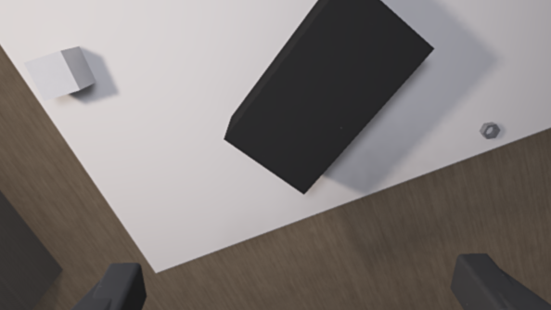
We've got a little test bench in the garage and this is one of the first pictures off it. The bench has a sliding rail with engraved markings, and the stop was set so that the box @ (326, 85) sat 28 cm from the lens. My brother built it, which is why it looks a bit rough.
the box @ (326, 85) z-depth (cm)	28
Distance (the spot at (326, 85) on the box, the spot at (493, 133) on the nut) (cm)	18.9
